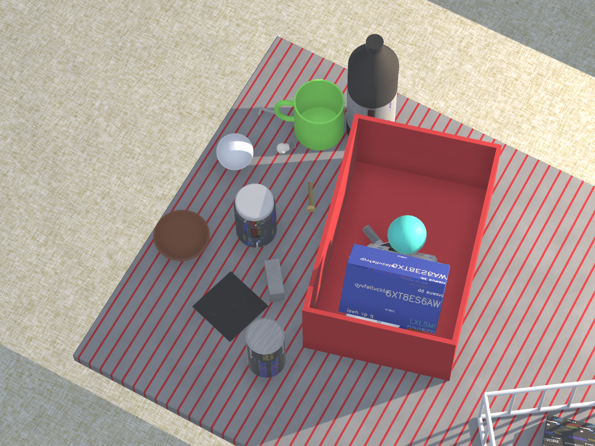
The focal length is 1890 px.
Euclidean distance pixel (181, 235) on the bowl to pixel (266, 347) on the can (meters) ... 0.32
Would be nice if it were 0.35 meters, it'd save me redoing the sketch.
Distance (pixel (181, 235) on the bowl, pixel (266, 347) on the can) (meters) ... 0.32
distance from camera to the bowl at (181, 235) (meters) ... 3.37
